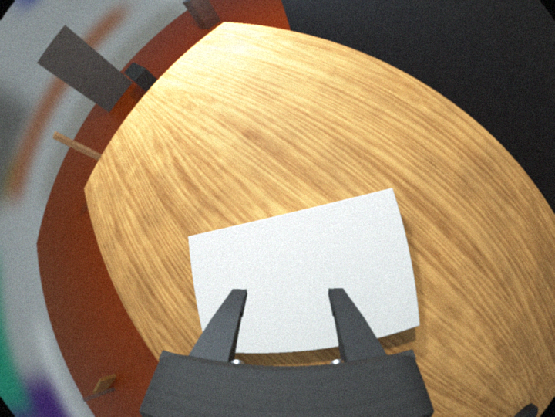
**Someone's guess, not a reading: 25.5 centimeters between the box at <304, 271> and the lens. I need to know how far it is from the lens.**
Close to 17 centimeters.

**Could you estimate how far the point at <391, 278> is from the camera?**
Roughly 14.9 centimeters.

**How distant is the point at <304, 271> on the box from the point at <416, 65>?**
roughly 52.2 centimeters

